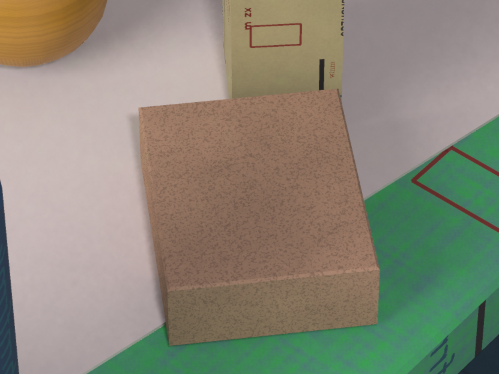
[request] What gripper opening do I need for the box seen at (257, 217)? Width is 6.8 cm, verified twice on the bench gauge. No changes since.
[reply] 6.8 cm.
